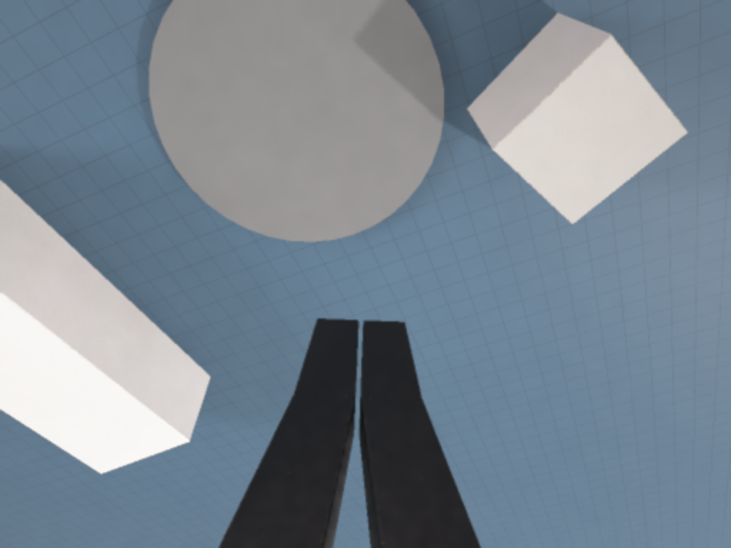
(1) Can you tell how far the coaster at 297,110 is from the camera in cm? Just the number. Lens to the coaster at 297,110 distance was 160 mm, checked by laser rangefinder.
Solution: 16
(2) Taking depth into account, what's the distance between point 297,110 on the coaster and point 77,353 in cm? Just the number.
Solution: 12.3
